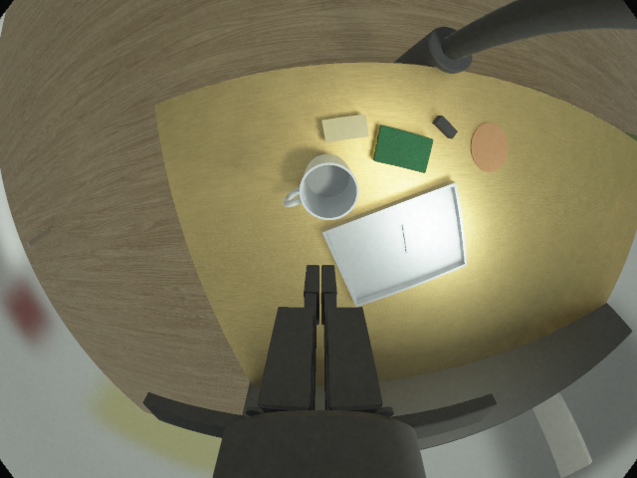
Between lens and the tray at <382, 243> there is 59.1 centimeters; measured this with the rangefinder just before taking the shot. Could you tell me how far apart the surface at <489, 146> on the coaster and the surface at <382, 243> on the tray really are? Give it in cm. about 37.9 centimeters
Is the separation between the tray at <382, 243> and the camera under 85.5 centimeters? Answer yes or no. yes
